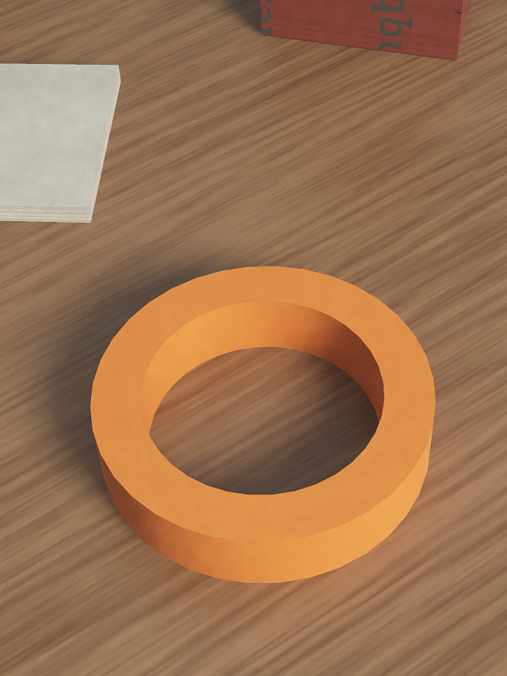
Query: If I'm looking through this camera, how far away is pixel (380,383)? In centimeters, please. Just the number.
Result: 39.7
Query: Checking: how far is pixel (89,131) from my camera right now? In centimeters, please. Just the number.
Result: 49.7
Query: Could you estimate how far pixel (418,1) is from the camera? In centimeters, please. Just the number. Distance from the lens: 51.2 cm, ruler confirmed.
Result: 51.2
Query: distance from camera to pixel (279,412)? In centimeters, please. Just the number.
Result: 41.6
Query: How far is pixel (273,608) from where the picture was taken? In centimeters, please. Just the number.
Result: 37
